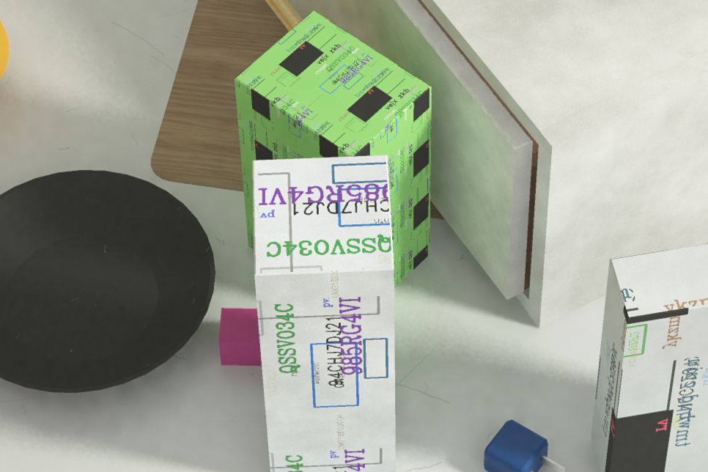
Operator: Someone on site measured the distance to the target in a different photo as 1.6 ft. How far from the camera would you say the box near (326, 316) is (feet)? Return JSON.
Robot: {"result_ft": 4.6}
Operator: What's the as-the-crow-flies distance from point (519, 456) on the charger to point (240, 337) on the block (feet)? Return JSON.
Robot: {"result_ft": 0.6}
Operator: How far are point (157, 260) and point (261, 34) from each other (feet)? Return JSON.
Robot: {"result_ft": 0.7}
